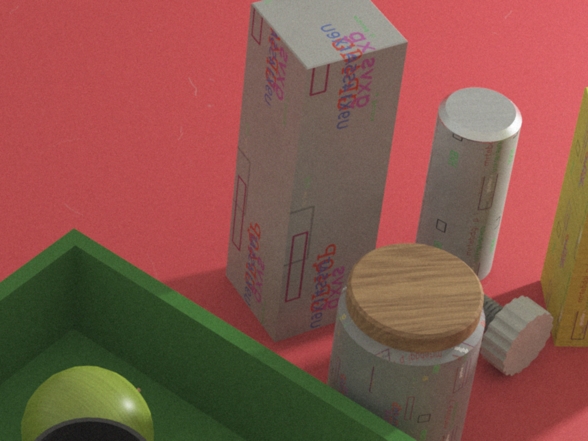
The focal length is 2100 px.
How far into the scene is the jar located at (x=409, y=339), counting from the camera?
117 cm, roughly.
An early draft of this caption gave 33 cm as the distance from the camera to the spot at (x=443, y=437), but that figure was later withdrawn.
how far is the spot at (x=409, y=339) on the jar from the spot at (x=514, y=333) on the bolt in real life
Around 15 cm, point to point.
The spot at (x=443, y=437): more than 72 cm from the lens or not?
Yes
